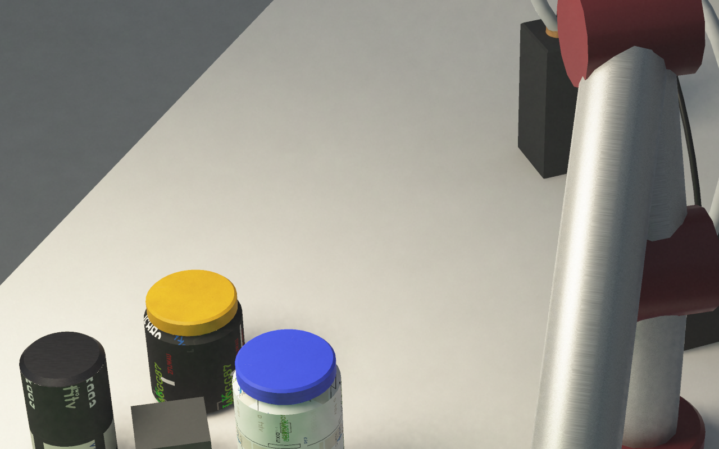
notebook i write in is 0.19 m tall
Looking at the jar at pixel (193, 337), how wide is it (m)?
0.08 m or so.
